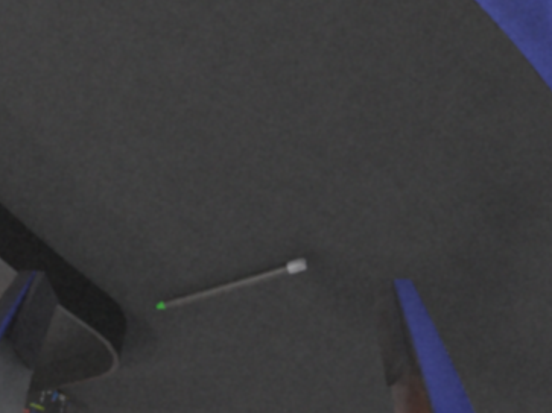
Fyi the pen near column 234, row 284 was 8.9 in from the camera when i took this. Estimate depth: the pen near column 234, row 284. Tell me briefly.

The answer is 8.9 in.

